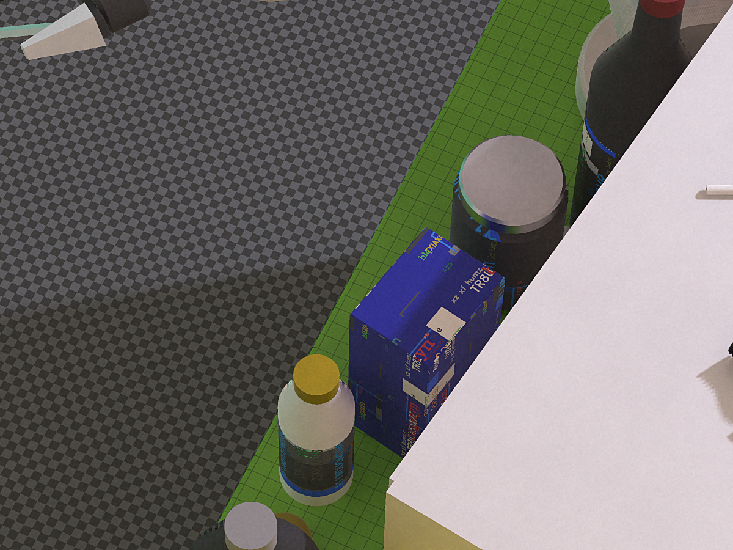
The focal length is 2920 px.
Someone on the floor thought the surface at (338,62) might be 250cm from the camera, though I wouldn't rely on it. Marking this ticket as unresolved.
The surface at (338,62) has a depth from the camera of 303cm.
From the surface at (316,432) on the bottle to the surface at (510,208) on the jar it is 21cm.
